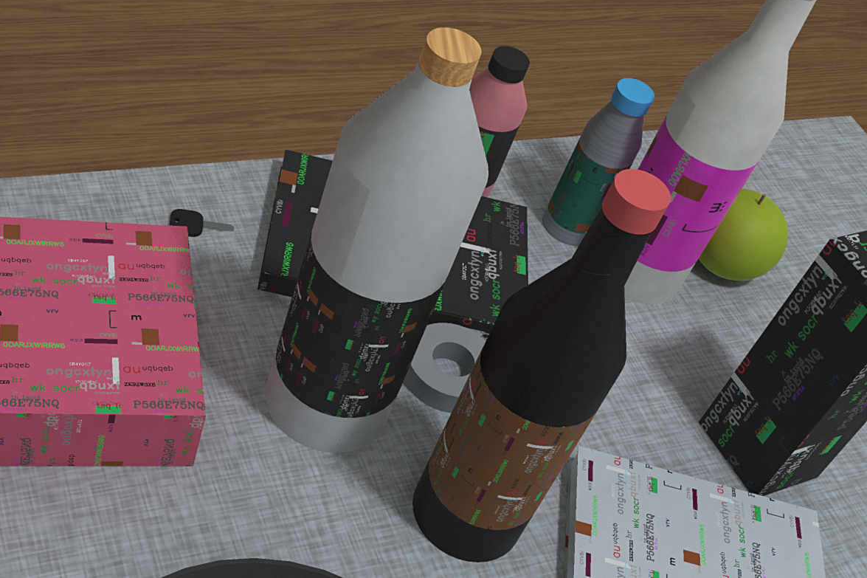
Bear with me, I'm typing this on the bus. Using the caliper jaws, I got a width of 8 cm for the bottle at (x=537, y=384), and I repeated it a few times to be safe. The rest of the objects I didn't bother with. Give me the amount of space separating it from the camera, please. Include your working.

Physical span = 8.0 cm, as given
Edges: (489, 334), (607, 393)
Apparent span = sqrt((607 - 489)^2 + (393 - 334)^2) = 132 px
Focal length ≈ 1270 px
Distance from the camera = focal length * physical span / apparent span = 1270 * 8.0 / 132 = 77.0 cm
